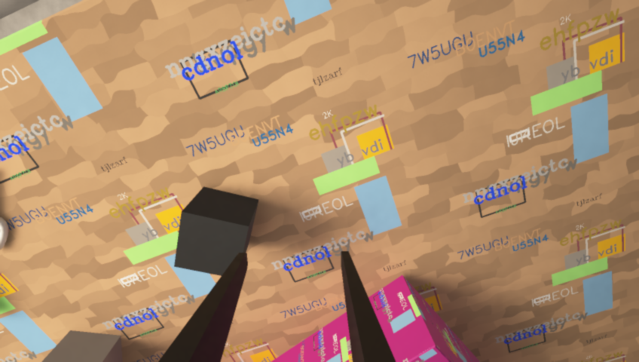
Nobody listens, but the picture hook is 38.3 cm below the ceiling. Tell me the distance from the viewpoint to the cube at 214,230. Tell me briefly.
Close to 19.3 cm.

